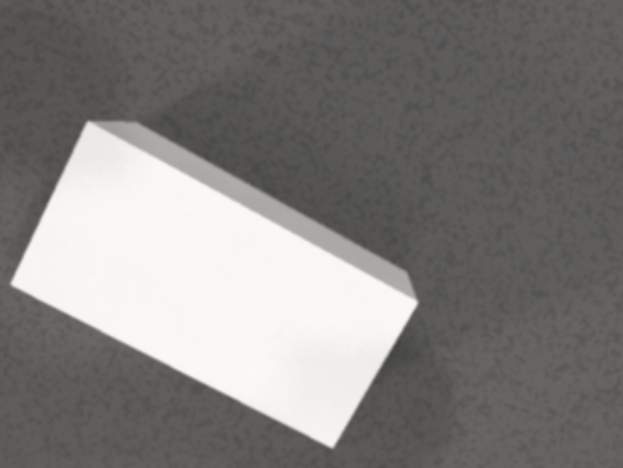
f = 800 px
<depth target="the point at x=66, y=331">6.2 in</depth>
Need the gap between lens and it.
6.2 in
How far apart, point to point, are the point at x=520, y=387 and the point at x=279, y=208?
2.3 in
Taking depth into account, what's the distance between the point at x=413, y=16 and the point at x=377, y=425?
3.1 in
